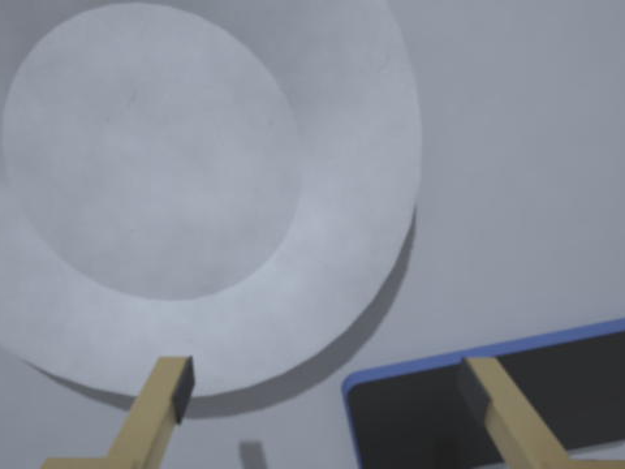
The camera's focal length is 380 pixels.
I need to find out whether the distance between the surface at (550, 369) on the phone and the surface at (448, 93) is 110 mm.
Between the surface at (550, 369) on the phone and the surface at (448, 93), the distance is 144 mm.
